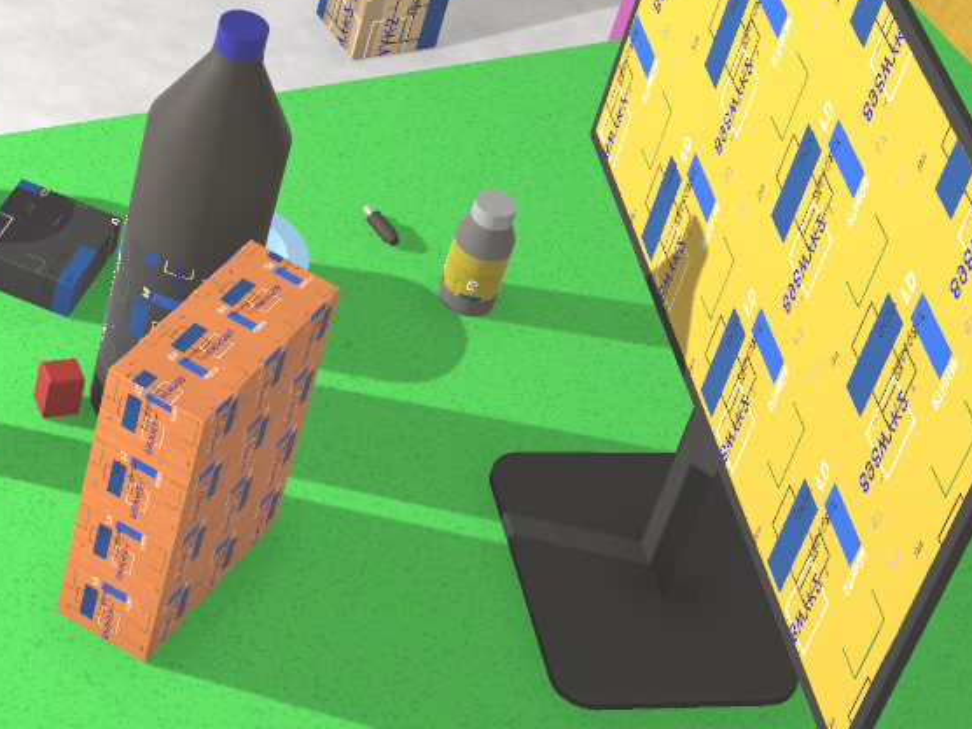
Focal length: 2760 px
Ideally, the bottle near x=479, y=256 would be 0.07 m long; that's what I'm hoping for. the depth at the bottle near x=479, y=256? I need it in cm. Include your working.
Physical size ~ 9.7 cm
Edges: (459, 314), (500, 191)
Size in the image = sqrt((500 - 459)**2 + (314 - 191)**2) = 130 px
Distance = focal length * physical size / size in the image = 2760 * 9.7 / 130 = 205.9 cm
